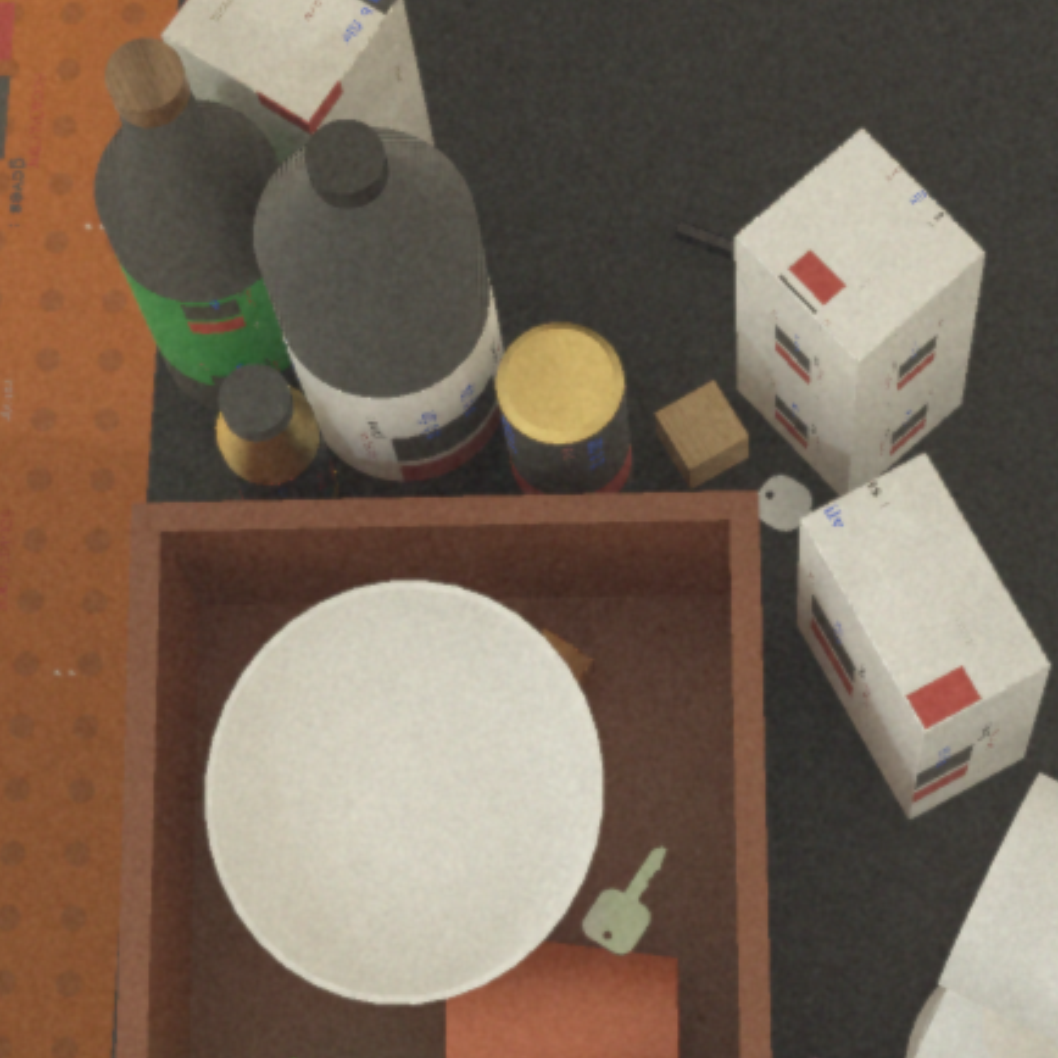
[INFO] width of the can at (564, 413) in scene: 0.05 m
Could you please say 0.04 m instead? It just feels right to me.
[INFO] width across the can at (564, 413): 0.05 m
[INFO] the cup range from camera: 1.57 m
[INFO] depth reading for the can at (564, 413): 1.6 m
